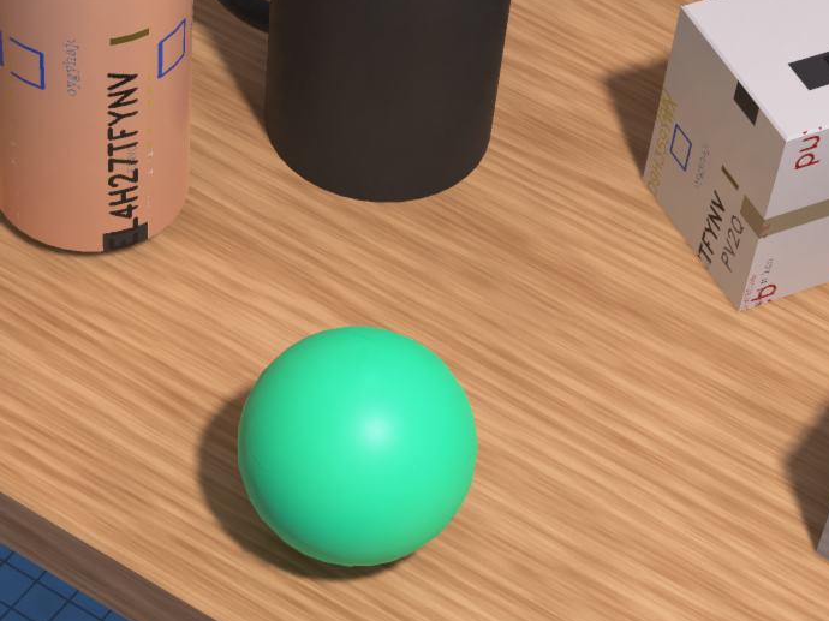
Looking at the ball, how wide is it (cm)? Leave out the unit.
6.5
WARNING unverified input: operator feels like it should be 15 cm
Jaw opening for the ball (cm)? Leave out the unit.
6.5
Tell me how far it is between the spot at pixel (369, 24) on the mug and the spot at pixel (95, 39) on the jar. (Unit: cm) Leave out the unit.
8.7
